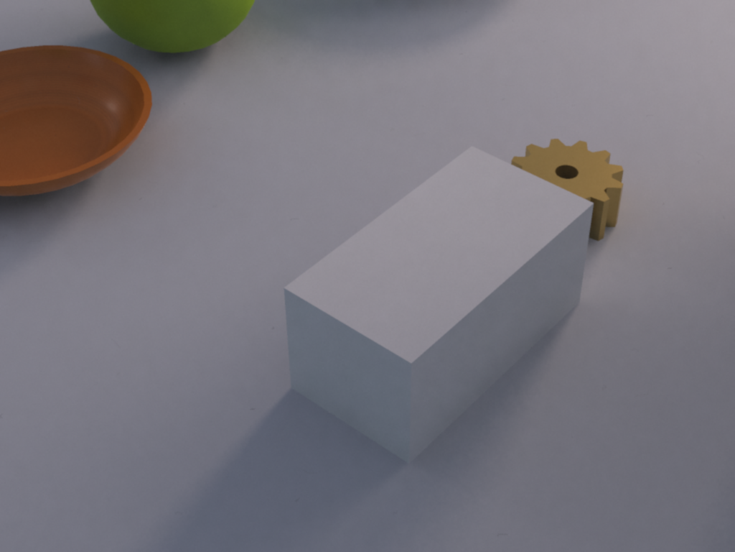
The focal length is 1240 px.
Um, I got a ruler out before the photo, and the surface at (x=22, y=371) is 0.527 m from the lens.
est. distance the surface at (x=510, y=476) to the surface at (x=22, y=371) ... 0.211 m.
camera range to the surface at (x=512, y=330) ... 0.511 m.
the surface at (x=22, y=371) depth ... 0.527 m.
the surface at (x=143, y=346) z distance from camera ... 0.537 m.
